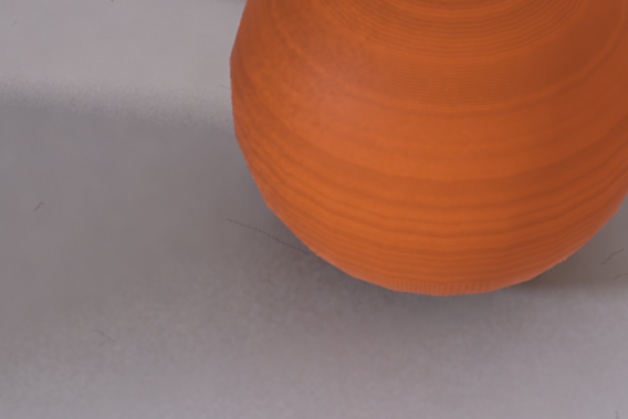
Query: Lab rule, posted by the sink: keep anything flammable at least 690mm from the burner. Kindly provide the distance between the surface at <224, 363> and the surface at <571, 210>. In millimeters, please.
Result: 72
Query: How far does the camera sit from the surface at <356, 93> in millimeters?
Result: 392
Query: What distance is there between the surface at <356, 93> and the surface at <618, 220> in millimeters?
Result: 84
